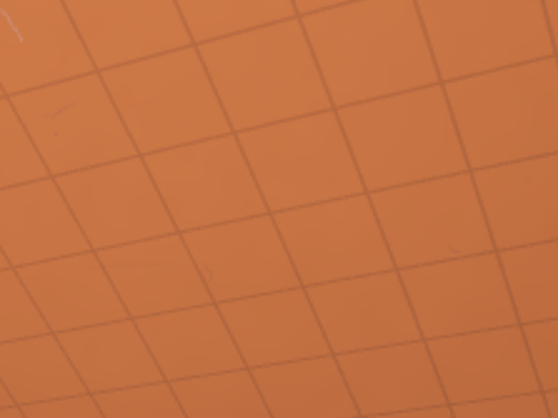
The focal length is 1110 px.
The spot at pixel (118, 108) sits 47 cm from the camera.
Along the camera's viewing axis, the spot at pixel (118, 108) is 47 cm out.
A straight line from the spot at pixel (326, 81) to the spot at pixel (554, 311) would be 16 cm long.
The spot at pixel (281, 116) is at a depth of 46 cm.
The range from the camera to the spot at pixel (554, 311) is 51 cm.
